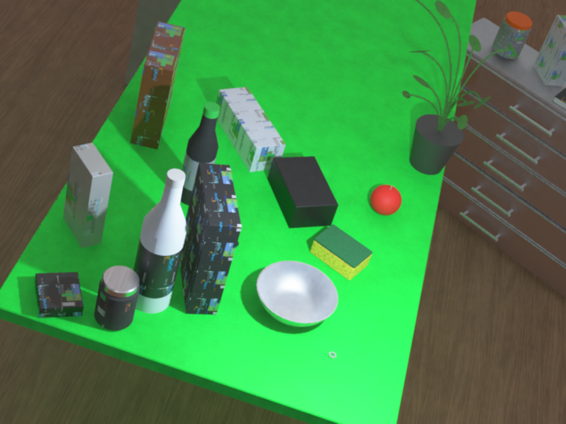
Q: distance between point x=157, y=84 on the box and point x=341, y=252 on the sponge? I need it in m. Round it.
0.5 m
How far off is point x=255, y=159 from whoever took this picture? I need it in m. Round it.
2.3 m
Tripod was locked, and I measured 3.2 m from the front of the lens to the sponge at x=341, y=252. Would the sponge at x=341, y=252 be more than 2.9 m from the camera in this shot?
yes
